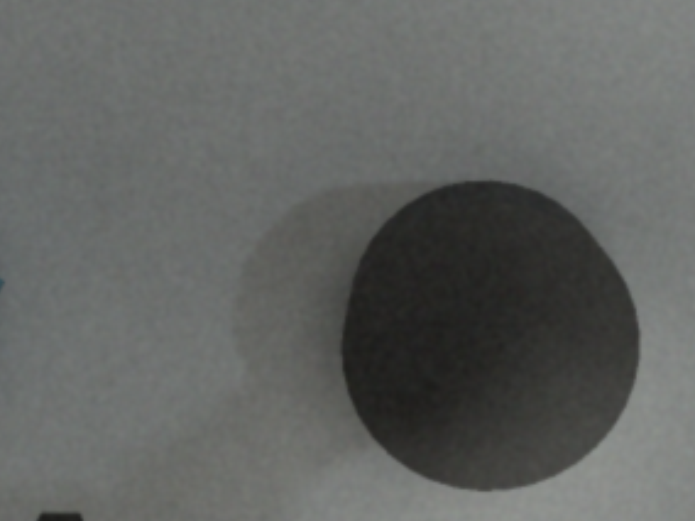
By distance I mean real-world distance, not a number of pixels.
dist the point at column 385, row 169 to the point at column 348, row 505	70 mm
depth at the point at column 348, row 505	239 mm
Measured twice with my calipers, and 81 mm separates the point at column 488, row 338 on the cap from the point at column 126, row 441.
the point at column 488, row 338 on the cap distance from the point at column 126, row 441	81 mm
